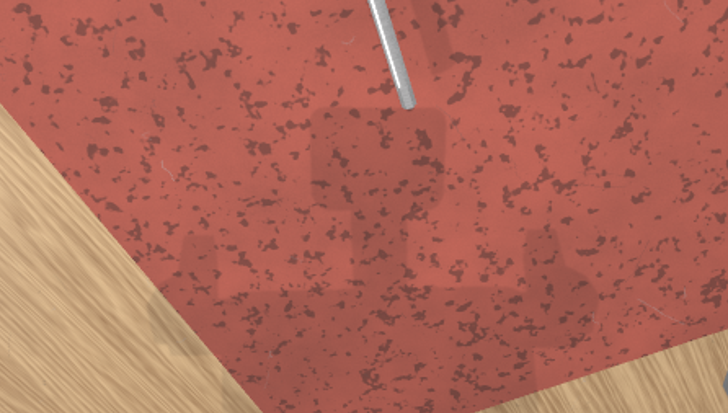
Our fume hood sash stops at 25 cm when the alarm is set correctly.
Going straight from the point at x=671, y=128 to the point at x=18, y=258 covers 28.8 cm.
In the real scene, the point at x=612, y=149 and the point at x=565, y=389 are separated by 14.8 cm, point to point.
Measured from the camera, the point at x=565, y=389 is 42.1 cm away.
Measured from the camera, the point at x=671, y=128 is 33 cm away.
